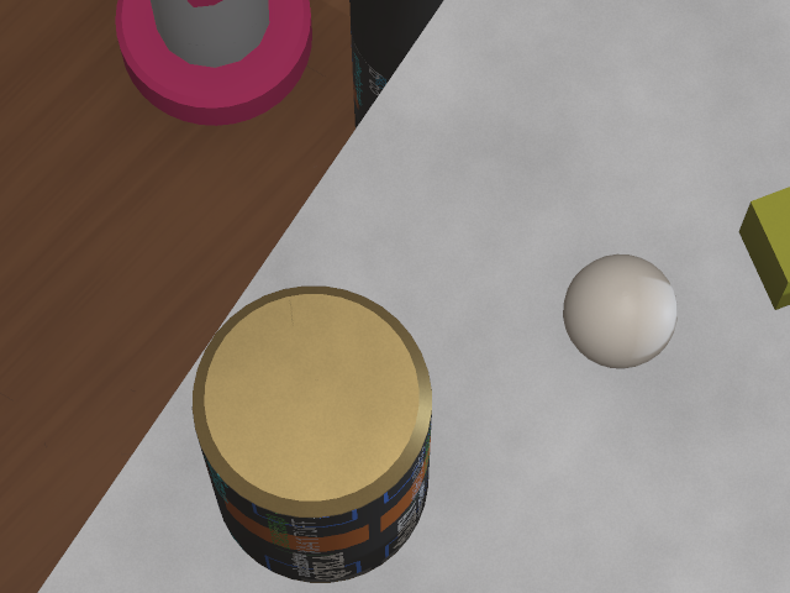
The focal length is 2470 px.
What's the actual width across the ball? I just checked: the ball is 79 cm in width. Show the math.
79 cm can't be right, so I'll go by the picture.
Depth ≈ 85.2 cm
Edges: (563, 311), (677, 311)
Size in pixels = 677 - 563 = 114 px
Actual size = depth × size in pixels / focal length = 85.2 × 114 / 2470 = 3.9 cm
